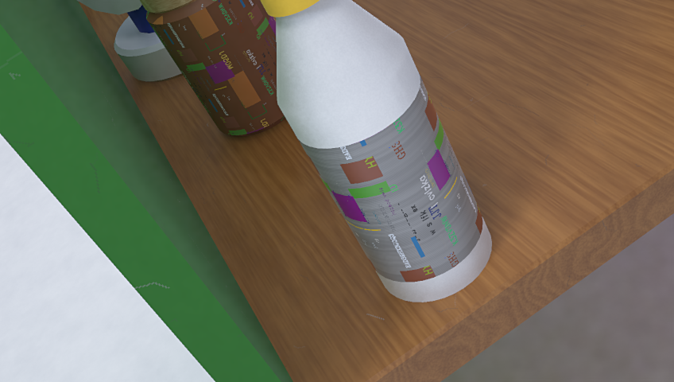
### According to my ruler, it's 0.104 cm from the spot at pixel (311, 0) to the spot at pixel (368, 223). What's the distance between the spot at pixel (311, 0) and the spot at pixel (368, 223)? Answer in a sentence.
0.104 cm can't be right. It looks like about 0.104 m.

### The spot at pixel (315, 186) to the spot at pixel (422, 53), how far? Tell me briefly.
Straight line: 0.13 m.

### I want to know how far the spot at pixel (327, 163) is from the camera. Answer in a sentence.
The spot at pixel (327, 163) sits about 0.342 m away.

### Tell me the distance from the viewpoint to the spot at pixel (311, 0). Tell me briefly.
Somewhere near 0.306 m.

